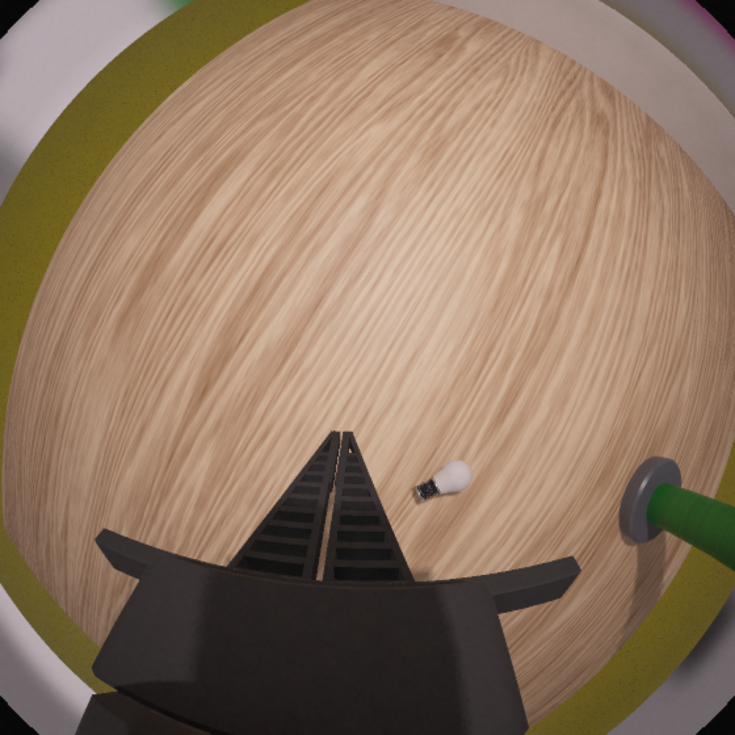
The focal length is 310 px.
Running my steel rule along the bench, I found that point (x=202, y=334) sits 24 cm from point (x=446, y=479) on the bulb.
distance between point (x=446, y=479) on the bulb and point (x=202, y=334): 24 cm.
